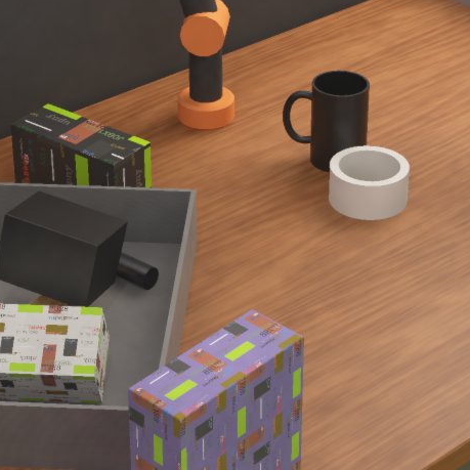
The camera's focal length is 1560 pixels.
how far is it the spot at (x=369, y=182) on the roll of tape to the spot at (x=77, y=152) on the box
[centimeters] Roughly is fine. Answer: About 35 centimeters apart.
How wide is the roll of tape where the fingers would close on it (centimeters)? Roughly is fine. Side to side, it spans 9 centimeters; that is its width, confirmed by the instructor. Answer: 9 centimeters
